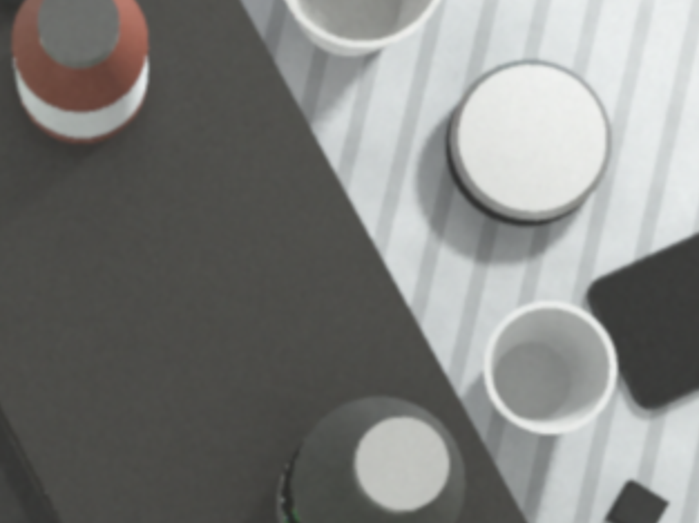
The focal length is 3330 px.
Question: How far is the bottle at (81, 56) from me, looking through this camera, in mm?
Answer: 1206 millimeters

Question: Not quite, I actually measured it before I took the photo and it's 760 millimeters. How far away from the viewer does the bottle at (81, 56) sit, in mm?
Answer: 760 millimeters

